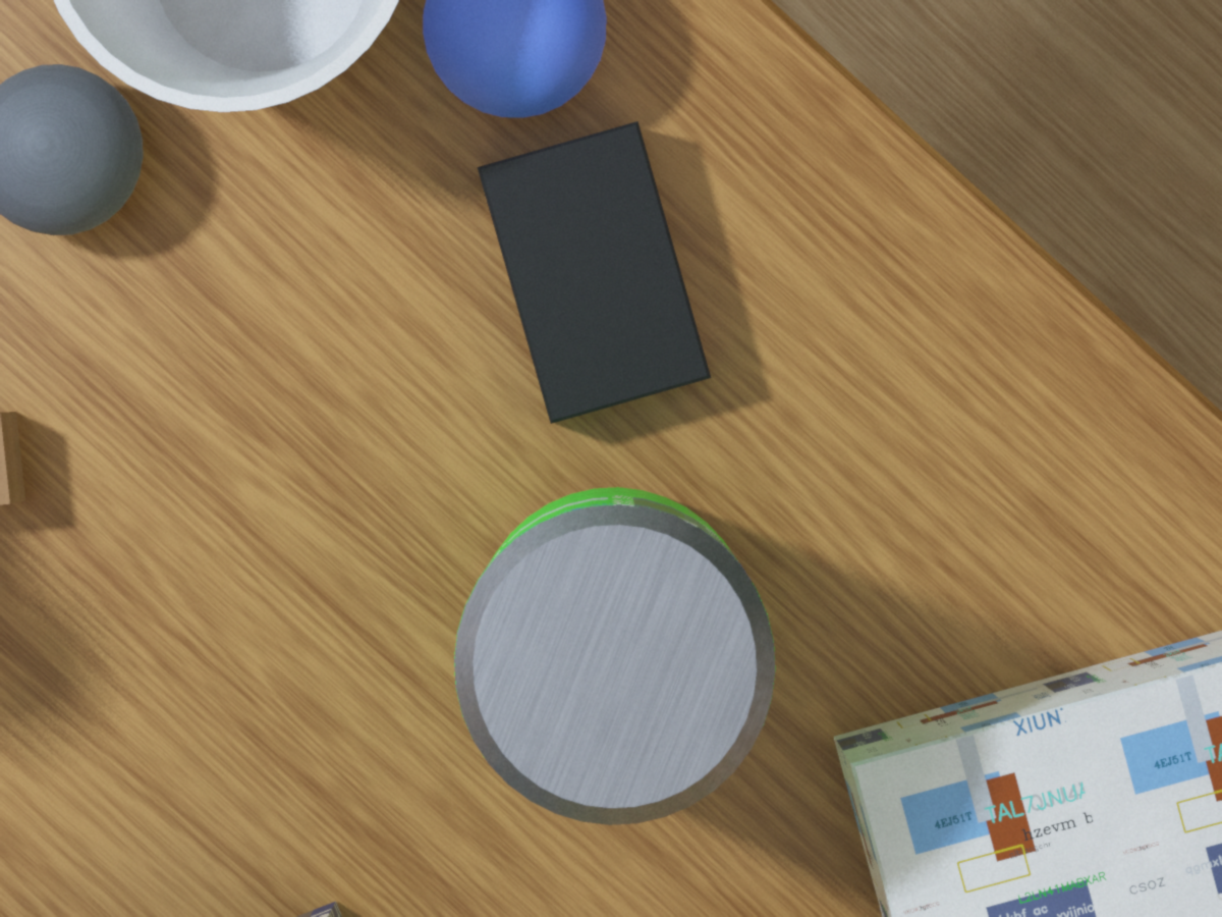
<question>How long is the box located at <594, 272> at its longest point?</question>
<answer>Roughly 6.2 centimetres.</answer>
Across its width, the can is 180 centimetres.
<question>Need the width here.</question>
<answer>About 6.6 centimetres, going by the photo. Is 180 centimetres a typo?</answer>
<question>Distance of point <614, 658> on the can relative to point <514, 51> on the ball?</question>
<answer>Looks like 15.6 centimetres.</answer>
